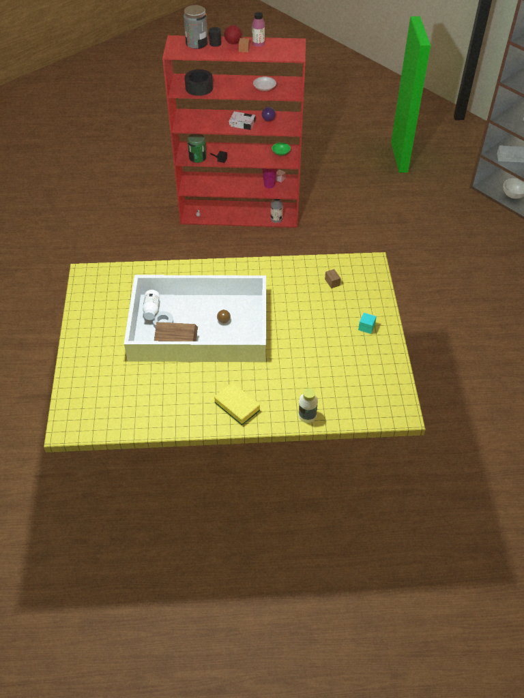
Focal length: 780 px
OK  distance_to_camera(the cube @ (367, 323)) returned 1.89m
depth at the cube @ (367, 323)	1.89m
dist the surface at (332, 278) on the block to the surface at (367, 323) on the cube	0.18m
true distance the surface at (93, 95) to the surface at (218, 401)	2.37m
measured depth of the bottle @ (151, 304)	1.9m
